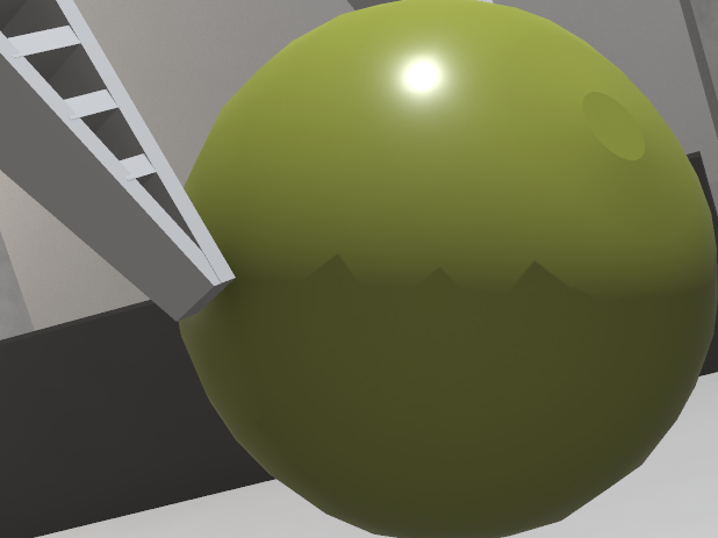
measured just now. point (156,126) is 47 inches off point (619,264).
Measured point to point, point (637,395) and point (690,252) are 0.9 inches apart.
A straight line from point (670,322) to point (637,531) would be 32.8 inches long.
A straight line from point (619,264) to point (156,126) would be 47 inches long.
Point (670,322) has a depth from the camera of 11 inches.
